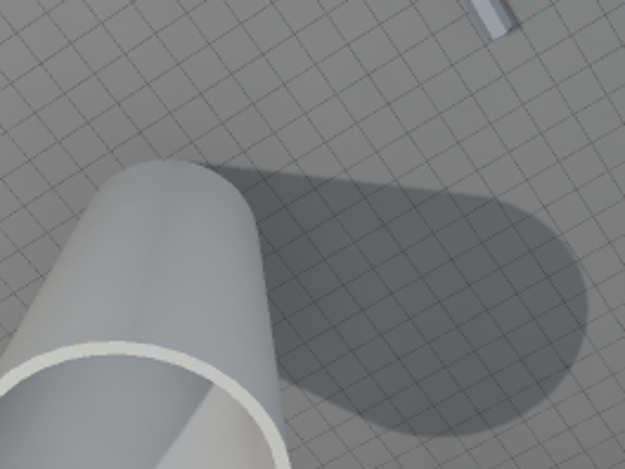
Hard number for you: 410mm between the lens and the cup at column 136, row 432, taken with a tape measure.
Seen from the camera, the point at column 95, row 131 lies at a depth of 436mm.
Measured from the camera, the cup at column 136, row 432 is 410mm away.
